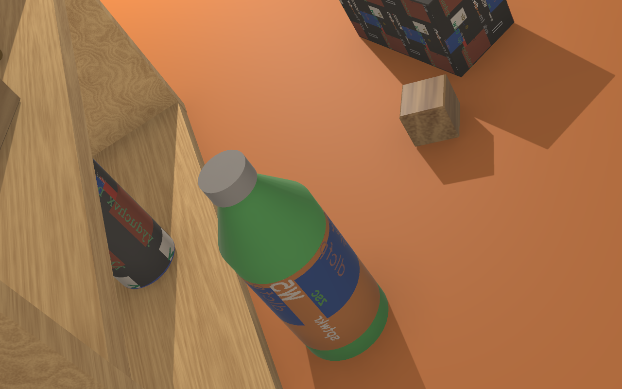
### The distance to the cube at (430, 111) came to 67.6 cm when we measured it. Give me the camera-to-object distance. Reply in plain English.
The scene depth at the cube at (430, 111) is 67.6 cm.

